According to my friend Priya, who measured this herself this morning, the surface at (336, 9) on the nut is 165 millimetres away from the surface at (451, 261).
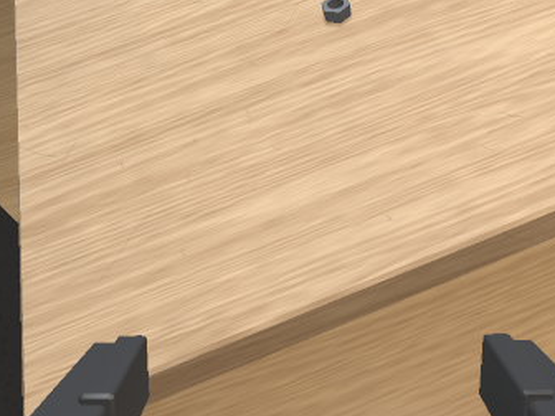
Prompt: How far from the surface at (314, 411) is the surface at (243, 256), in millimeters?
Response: Around 762 millimetres.

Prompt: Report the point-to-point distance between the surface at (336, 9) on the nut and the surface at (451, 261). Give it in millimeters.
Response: 165 millimetres.

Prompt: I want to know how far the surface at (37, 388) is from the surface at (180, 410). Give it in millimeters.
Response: Around 808 millimetres.

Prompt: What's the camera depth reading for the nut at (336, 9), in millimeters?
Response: Around 331 millimetres.

